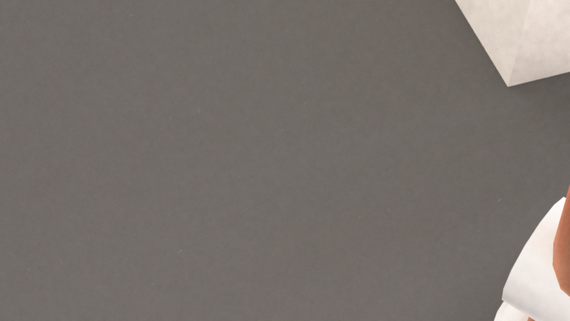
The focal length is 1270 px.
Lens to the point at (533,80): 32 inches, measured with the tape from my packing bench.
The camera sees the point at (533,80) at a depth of 32 inches.
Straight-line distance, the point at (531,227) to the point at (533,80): 4.6 inches.
